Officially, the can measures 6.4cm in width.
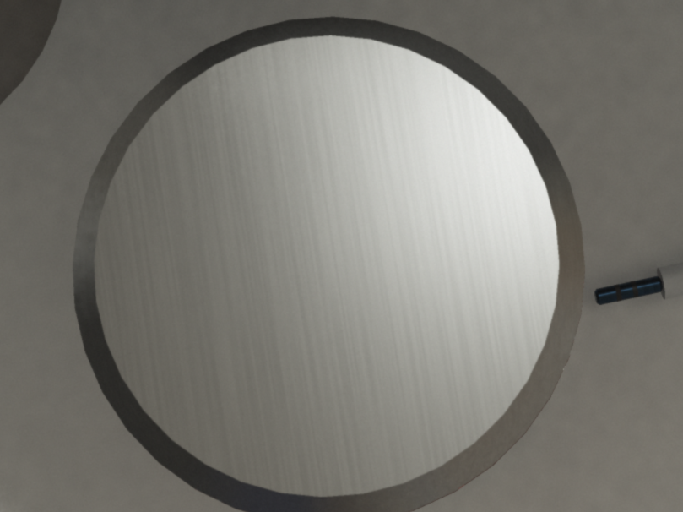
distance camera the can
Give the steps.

True span = 6.4 cm (from the question)
Edges: (148, 451), (508, 90)
Span in the image = sqrt((508 - 148)^2 + (451 - 90)^2) = 510 px
Focal length ≈ 1610 px
Distance = focal length * true span / span in the image = 1610 * 6.4 / 510 = 20.2 cm
